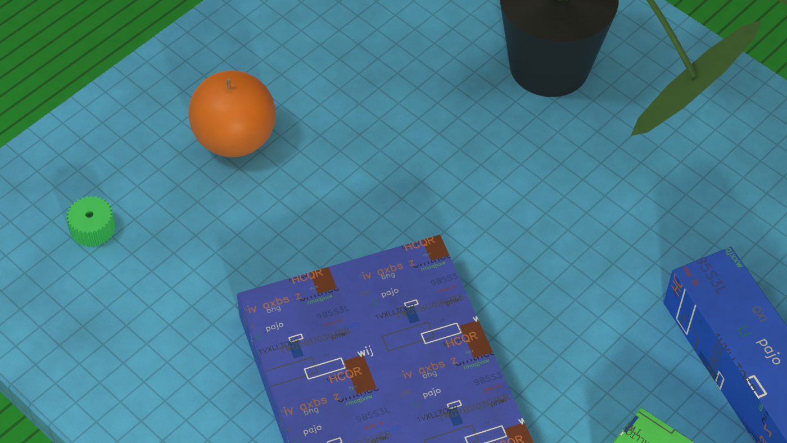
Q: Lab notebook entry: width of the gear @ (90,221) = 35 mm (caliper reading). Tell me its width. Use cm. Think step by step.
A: Physical size ≈ 3.5 cm, as given
So the width is 3.5 cm.
